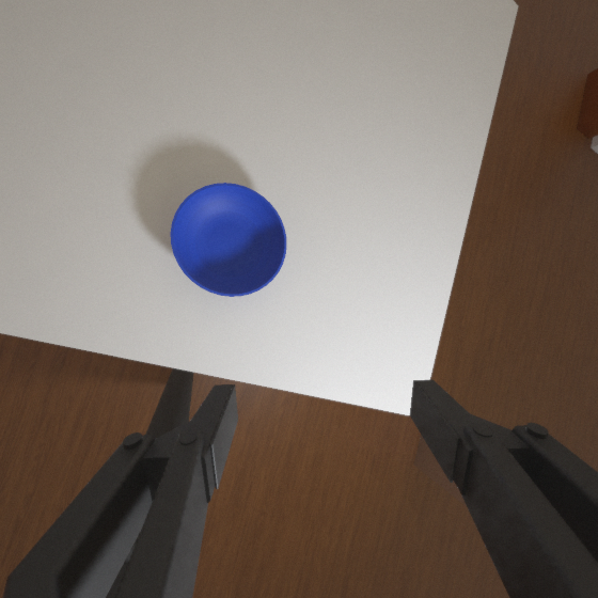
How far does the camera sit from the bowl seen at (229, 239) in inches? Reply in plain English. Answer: Somewhere near 13.9 inches.
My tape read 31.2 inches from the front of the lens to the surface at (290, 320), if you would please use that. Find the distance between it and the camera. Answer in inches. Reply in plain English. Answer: The depth is 31.2 inches.
